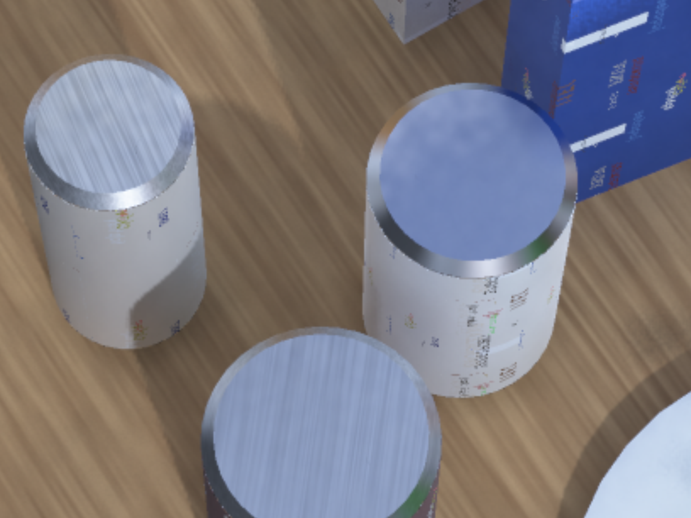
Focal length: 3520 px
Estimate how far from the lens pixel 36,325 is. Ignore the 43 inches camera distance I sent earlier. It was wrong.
47.5 inches
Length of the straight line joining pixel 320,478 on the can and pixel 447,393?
5 inches
